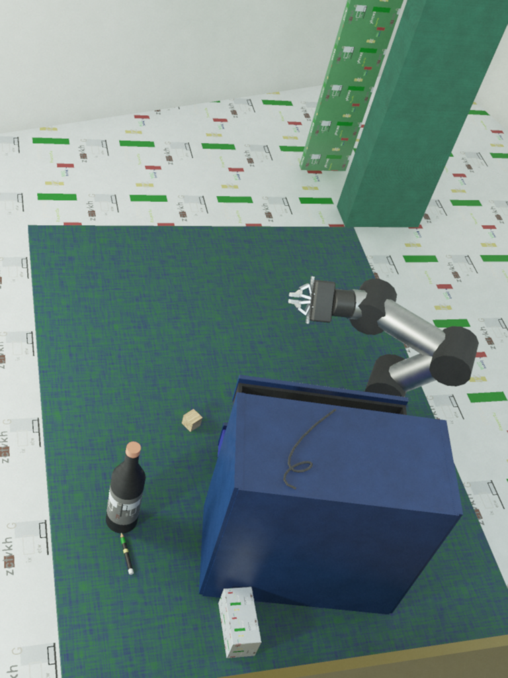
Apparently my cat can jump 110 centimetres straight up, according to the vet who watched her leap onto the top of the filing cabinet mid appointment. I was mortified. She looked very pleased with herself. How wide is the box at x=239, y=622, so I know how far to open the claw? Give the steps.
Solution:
Depth ≈ 191.6 cm
Endpoints: (221, 624), (257, 619)
Size in the image = √((257 − 221)² + (624 − 619)²) = 36 px
Focal length ≈ 870 px
True size = depth × size in the image ÷ focal length = 191.6 × 36 ÷ 870 = 7.9 cm
